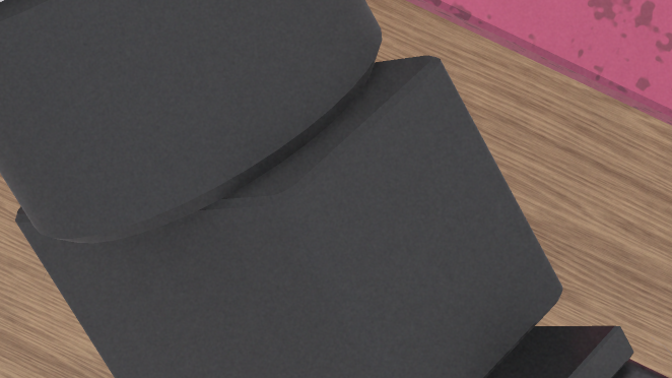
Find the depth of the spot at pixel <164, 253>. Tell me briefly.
Its depth is about 37 centimetres.

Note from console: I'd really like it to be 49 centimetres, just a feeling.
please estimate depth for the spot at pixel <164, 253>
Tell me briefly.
That's 37 centimetres.

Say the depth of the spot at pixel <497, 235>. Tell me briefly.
That's 36.5 centimetres.

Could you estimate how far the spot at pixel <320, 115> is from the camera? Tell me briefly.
About 35.1 centimetres.

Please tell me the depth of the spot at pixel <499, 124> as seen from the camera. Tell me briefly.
It's roughly 152.9 centimetres from the lens.

